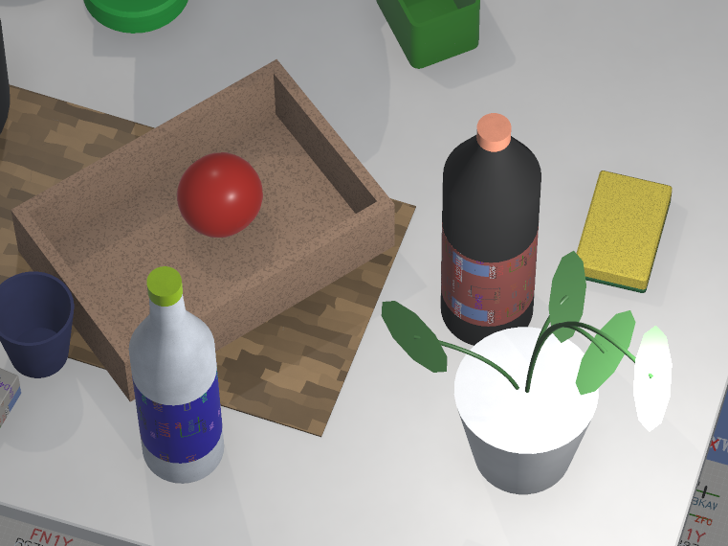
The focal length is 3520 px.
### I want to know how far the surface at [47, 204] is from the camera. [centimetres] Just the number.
331

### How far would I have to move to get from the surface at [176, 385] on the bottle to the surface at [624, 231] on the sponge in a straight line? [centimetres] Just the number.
51

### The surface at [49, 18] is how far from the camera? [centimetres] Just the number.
351

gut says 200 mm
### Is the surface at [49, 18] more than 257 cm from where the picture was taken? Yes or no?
yes

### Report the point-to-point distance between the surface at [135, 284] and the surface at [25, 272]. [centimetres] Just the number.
13

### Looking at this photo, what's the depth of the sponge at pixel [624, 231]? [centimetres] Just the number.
335

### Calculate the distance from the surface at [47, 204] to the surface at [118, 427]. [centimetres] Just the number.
22

